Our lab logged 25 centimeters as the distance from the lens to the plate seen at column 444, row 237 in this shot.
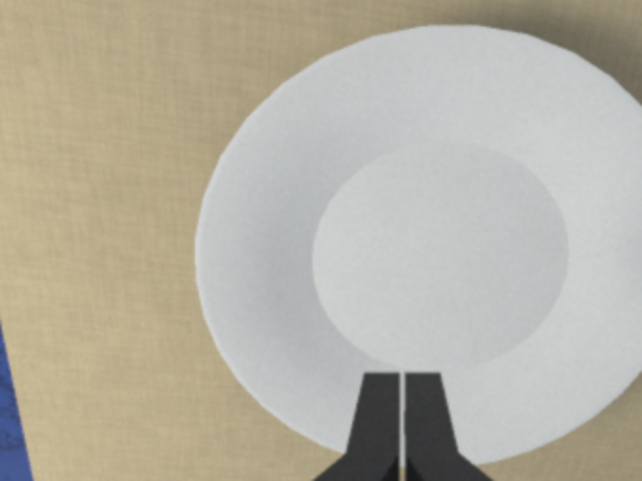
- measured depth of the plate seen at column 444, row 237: 25 centimeters.
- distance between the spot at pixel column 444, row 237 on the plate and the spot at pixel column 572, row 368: 11 centimeters.
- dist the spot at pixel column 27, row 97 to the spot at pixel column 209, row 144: 8 centimeters.
